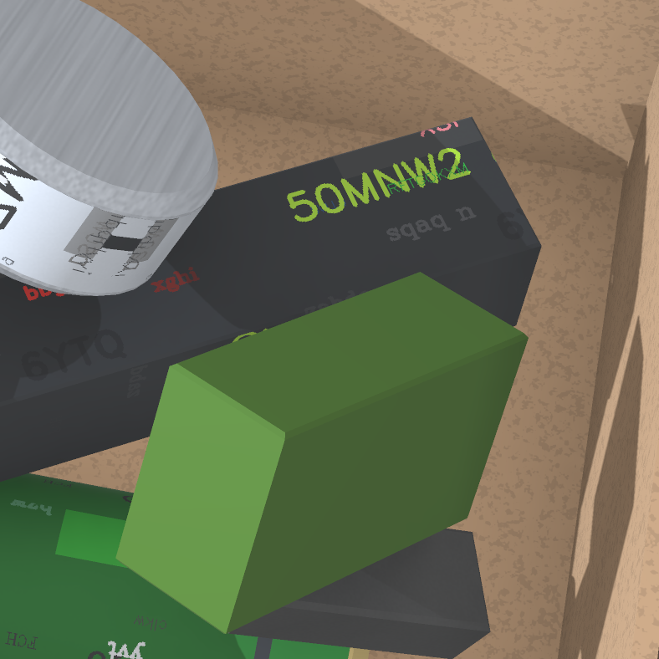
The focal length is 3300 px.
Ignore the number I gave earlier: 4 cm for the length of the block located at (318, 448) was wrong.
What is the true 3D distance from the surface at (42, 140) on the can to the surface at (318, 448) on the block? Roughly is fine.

10 cm

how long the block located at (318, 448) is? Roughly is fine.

11 cm

